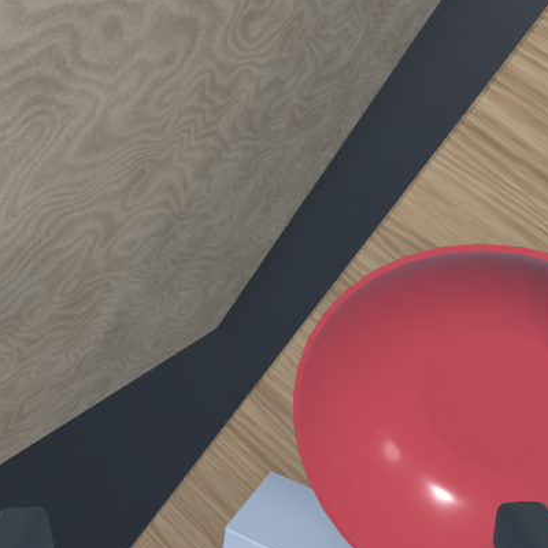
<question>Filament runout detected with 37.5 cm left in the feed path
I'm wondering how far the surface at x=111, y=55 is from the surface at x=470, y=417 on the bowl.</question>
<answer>29.2 cm</answer>
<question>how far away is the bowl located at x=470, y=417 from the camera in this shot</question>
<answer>31.5 cm</answer>
